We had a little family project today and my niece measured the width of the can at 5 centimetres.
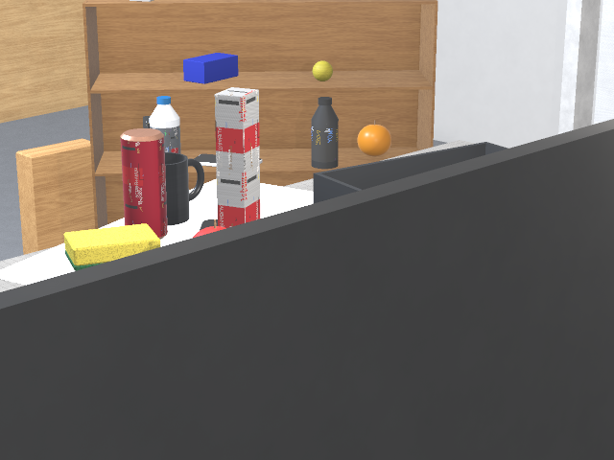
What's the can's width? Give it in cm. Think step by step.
Real size ~ 5.0 cm, as given
No estimate is needed, so the answer is 5.0 cm.
